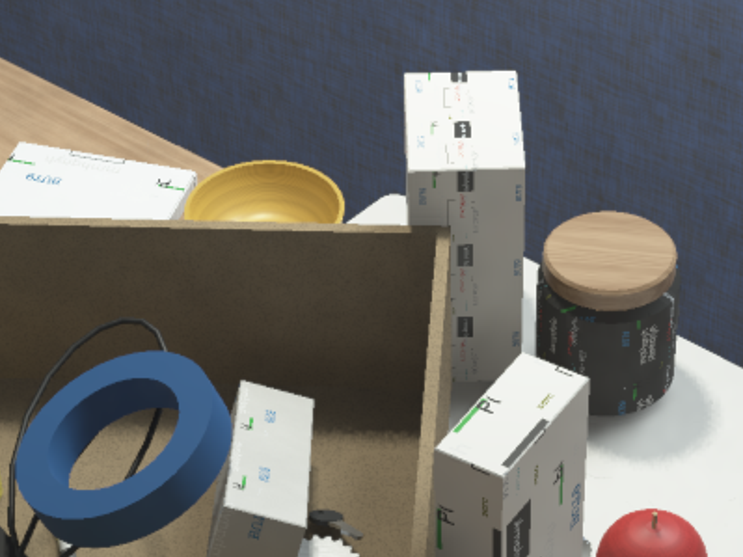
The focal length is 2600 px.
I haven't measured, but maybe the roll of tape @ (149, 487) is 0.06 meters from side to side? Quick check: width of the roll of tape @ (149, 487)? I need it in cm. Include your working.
Depth: about 133.0 cm
Opposite edges: (33, 510), (213, 390)
Span in pixels = sqrt((213 - 33)^2 + (510 - 390)^2) = 216 px
Real span = depth * span in pixels / focal length = 133.0 * 216 / 2600 = 11.0 cm
